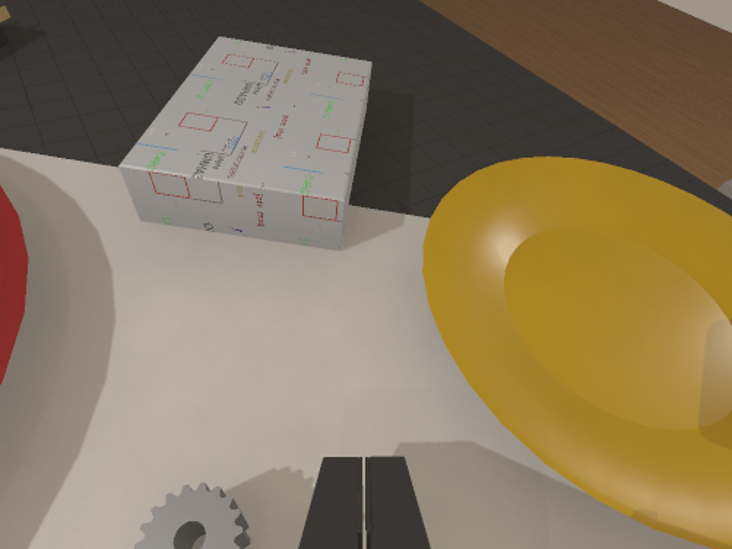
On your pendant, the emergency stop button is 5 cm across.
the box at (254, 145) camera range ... 18 cm.
